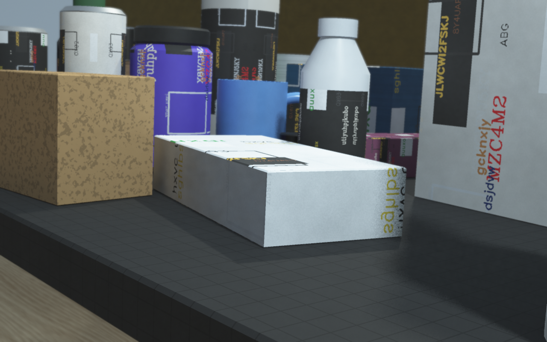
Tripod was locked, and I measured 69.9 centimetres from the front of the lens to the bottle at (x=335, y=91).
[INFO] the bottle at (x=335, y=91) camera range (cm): 69.9
